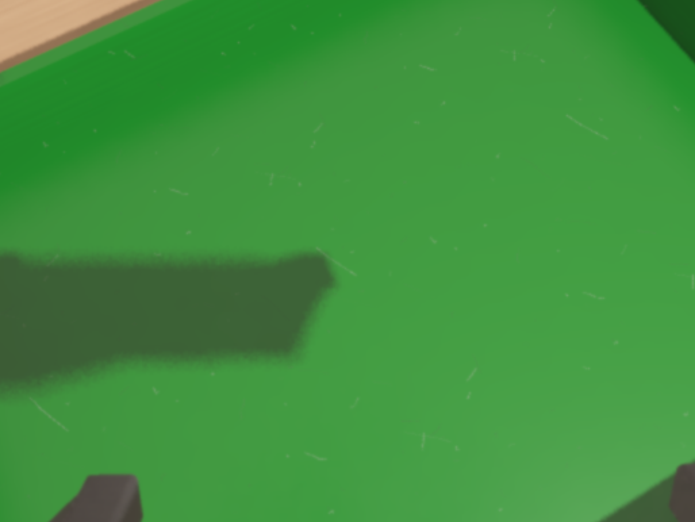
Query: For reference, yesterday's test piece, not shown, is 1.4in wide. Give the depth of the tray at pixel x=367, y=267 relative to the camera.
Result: The depth is 8.9in.
